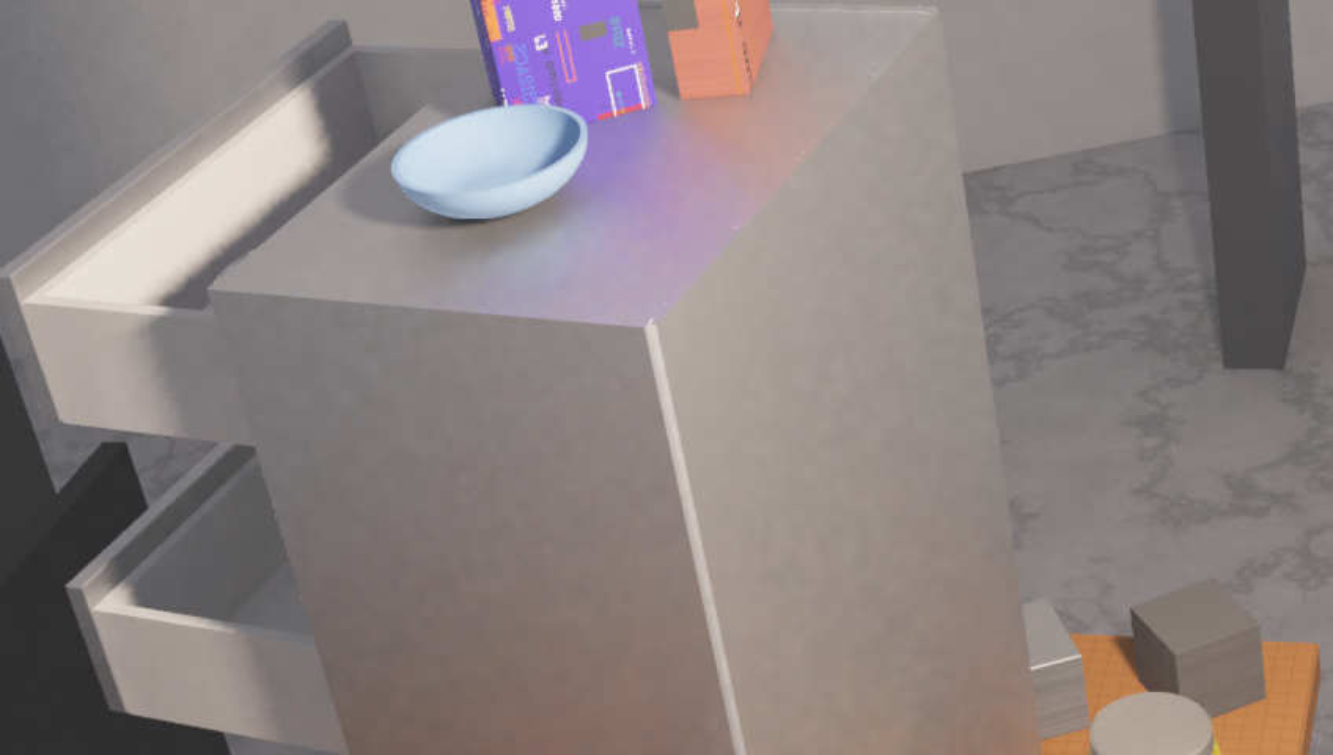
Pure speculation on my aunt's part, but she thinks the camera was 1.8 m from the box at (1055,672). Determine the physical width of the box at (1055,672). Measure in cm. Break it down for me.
Depth ≈ 158.7 cm
Endpoints: (1031, 671), (1082, 663)
Apparent size = sqrt((1082 - 1031)^2 + (671 - 663)^2) = 52 px
Focal length ≈ 2580 px
Actual size = depth * apparent size / focal length = 158.7 * 52 / 2580 = 3.2 cm
